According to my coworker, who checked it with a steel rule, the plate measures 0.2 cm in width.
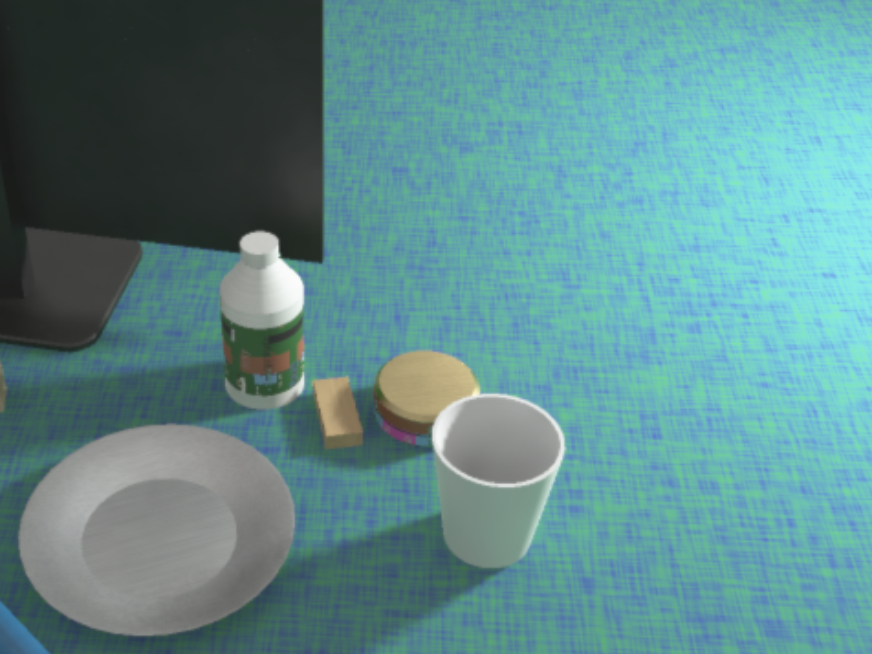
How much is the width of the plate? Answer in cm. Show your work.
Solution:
0.2 cm can't be right, so I'll go by the picture.
Distance from the camera ≈ 92.4 cm
Edge pixels: (21, 530), (294, 530)
Span in the image = 294 - 21 = 273 px
Focal length ≈ 1260 px
True span = distance from the camera * span in the image / focal length = 92.4 * 273 / 1260 = 20.0 cm
